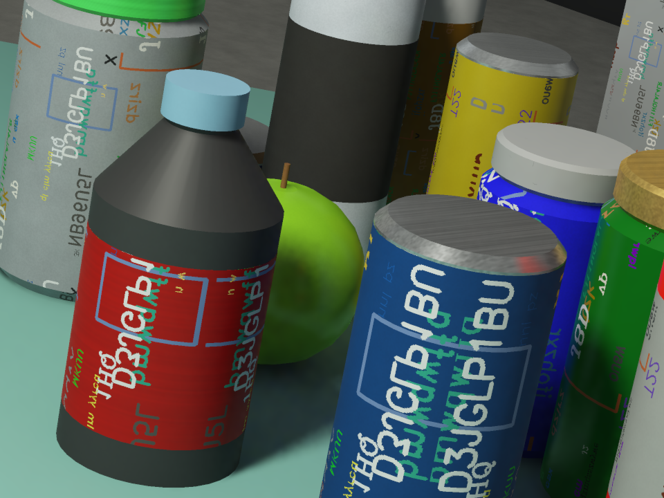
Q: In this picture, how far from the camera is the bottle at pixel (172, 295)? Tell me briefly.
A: Somewhere near 77.1 cm.
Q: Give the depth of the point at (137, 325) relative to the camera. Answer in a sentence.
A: Its depth is about 77.6 cm.
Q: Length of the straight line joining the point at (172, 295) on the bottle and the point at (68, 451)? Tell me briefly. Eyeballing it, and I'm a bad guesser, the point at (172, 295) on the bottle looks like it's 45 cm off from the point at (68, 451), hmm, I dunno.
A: Just about 7.9 cm.
